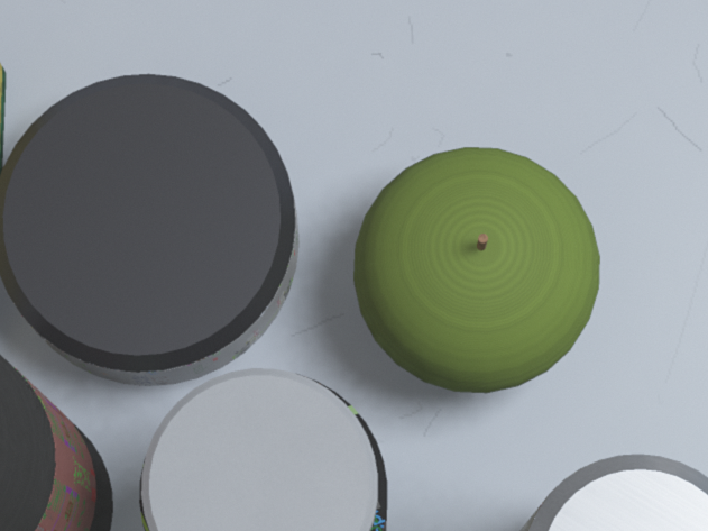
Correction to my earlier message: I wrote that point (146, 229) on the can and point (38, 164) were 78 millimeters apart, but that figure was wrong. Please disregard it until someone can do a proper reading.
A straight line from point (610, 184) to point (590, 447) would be 77 millimeters long.
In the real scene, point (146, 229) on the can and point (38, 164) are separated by 36 millimeters, point to point.
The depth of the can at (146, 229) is 611 millimeters.
